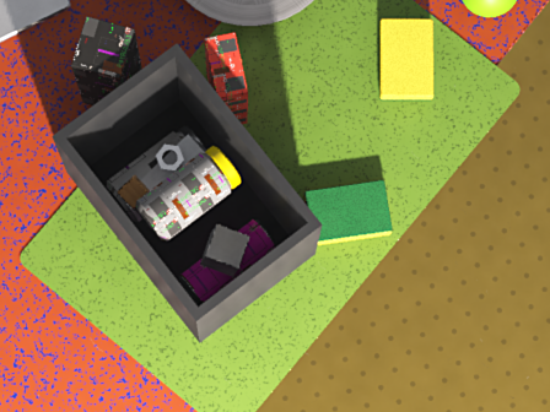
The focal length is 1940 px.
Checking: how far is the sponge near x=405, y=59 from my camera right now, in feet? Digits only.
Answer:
8.8
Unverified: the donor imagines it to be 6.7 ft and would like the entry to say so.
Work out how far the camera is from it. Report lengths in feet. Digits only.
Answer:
8.8
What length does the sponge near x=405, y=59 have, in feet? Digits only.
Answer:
0.4
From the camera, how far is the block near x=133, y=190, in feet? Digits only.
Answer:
8.2
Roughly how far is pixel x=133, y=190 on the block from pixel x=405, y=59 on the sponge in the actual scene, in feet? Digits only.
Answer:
1.5
